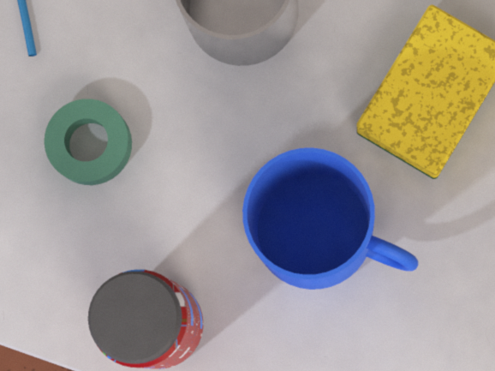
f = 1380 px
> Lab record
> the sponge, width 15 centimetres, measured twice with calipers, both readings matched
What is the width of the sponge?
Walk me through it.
True span ≈ 15.0 cm (as stated)
There's nothing to calculate: the width is 15.0 cm.
